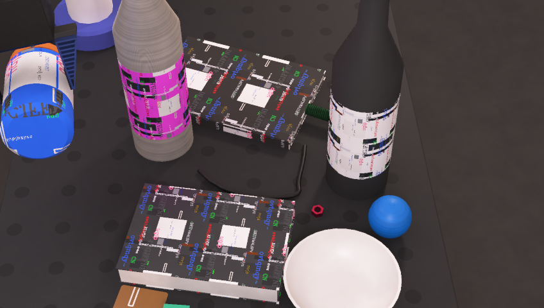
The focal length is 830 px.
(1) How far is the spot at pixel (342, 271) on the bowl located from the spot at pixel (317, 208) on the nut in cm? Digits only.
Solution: 9.3
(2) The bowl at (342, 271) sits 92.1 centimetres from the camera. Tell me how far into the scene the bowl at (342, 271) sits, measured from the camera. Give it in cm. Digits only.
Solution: 92.1
